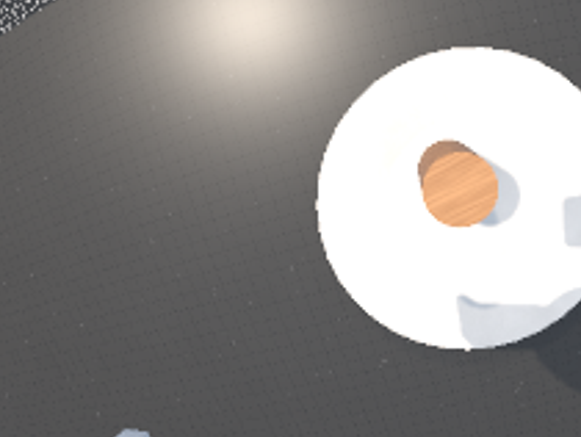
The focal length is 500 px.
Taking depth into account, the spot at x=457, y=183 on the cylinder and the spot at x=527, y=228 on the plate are 0.11 meters apart.
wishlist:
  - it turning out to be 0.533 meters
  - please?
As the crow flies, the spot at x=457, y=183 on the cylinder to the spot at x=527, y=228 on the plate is 0.11 meters.
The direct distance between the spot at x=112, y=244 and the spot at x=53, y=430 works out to 0.255 meters.
